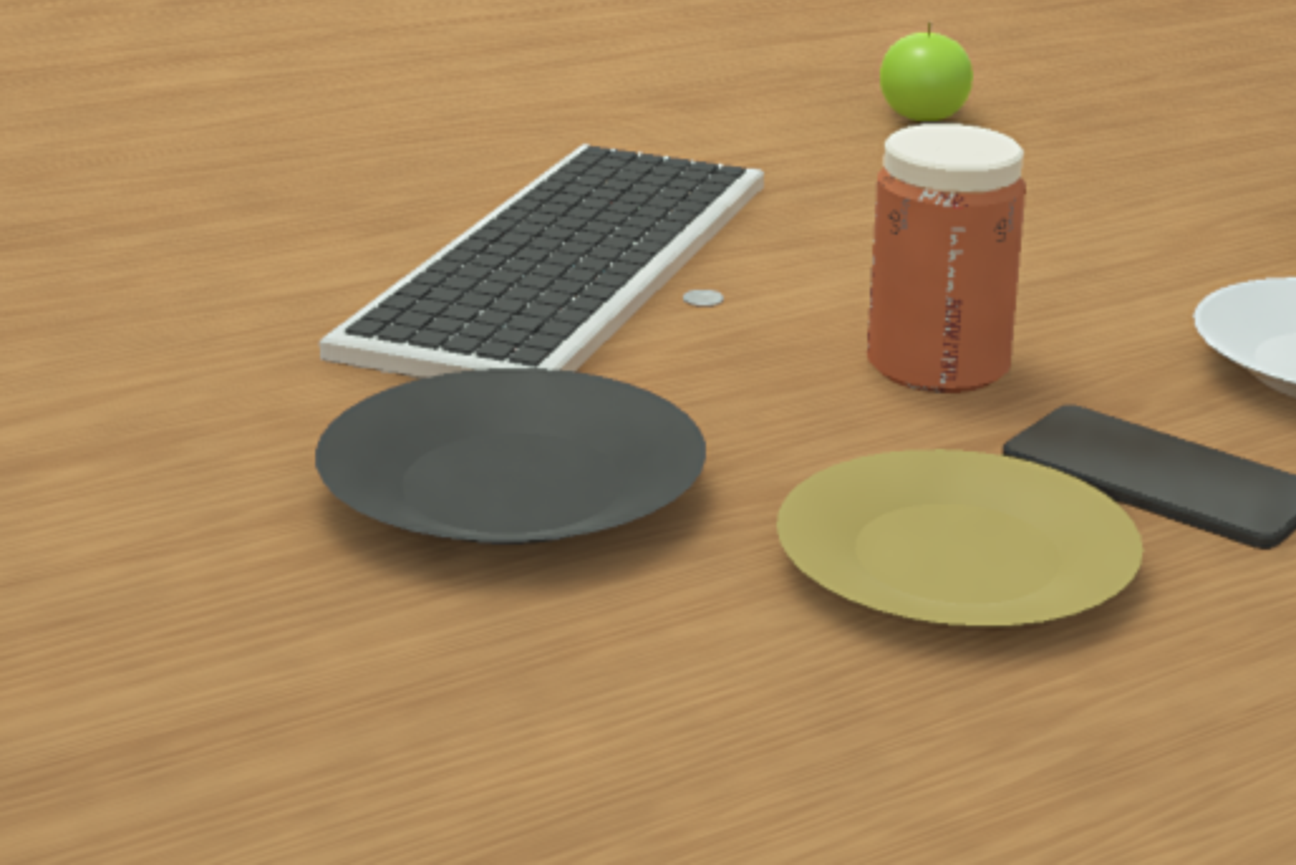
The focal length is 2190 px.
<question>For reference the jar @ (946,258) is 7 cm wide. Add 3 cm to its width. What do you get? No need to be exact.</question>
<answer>10 cm</answer>
